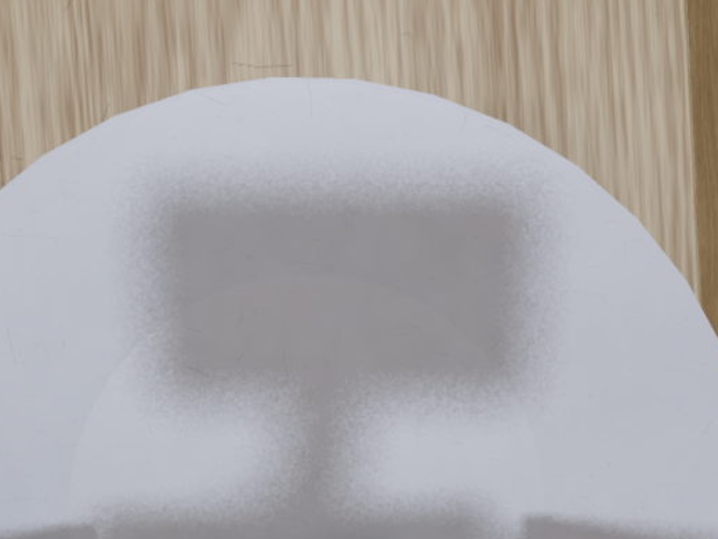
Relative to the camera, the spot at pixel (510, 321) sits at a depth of 16.4 cm.
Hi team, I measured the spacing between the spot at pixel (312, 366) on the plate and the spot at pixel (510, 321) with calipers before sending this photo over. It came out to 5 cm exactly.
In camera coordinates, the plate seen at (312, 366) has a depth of 16.5 cm.
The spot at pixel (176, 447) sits 16.4 cm from the camera.
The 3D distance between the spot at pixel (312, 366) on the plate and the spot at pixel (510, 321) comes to 5 cm.
